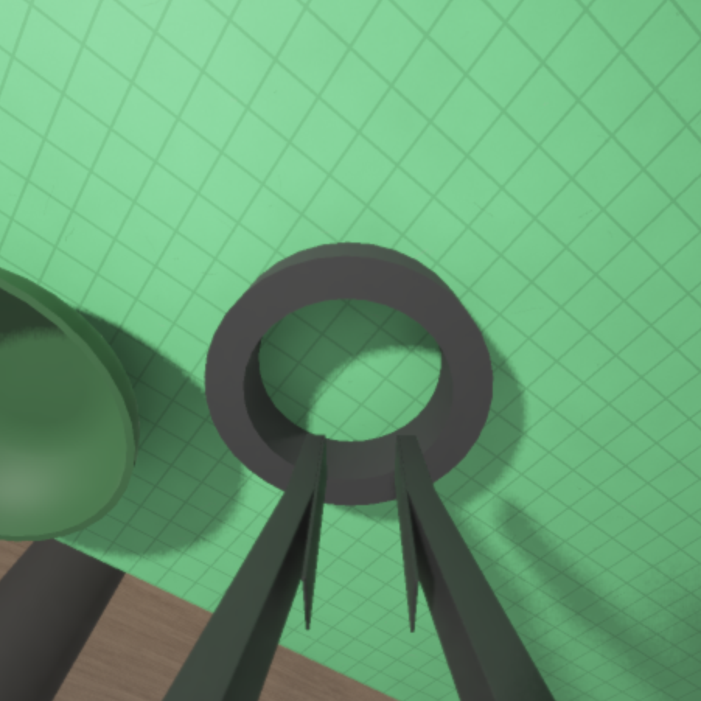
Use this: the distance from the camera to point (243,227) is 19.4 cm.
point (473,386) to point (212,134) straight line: 16.9 cm.
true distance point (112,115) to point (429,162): 14.5 cm.
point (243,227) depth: 19.4 cm.
